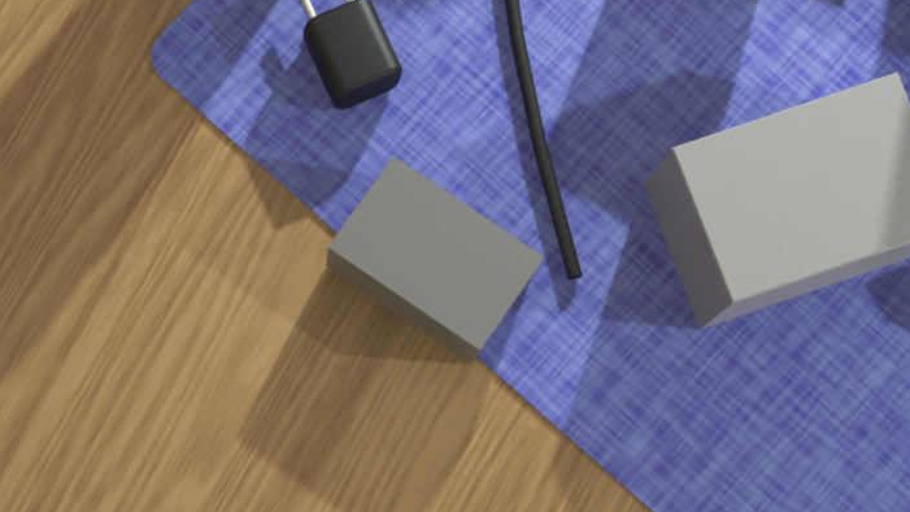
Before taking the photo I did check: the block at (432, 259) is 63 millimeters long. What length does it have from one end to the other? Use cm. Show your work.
Physical size ~ 6.3 cm, as given
No estimate is needed, so the answer is 6.3 cm.
